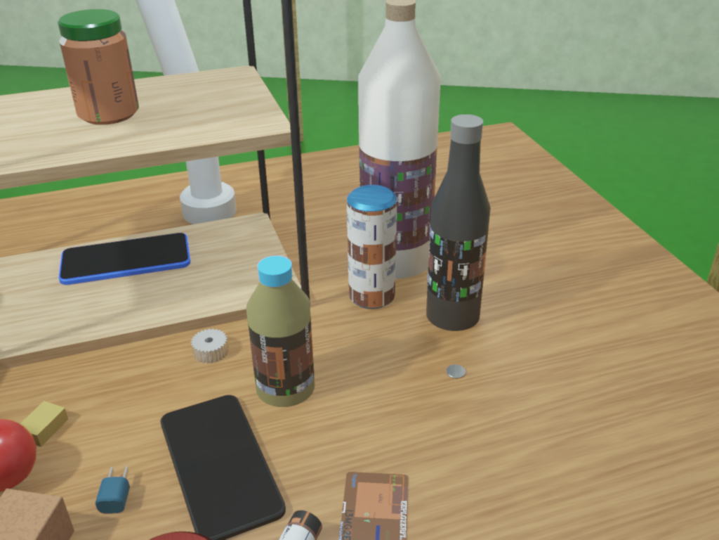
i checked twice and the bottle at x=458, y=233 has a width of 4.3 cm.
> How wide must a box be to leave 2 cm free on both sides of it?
8.3 cm
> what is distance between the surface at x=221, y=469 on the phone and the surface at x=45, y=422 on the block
12.9 cm
